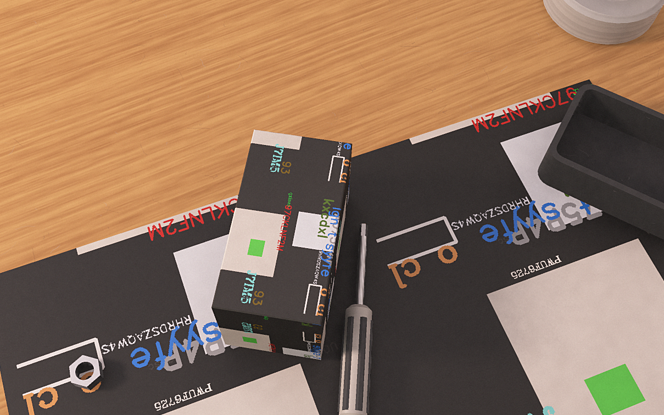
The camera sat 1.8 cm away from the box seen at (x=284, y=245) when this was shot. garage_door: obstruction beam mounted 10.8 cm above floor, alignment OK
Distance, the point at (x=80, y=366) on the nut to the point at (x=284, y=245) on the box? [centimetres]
My estimate is 16.7 cm.
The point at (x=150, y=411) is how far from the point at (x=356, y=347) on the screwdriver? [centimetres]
About 14.4 cm, straight-line.
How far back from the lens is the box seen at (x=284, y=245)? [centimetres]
1.8 cm can't be right. It looks like about 49.3 cm.
